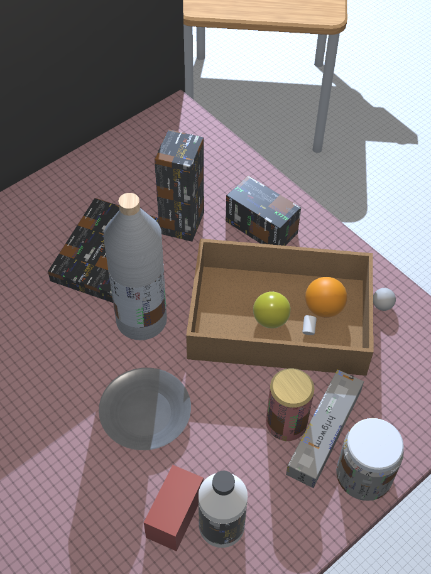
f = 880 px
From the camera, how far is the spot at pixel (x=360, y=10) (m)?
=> The depth is 2.97 metres.
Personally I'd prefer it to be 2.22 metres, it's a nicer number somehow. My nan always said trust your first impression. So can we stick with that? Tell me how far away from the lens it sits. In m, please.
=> 2.97 metres or so.
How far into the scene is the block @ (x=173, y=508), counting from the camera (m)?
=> The camera is 1.26 metres from the block @ (x=173, y=508).
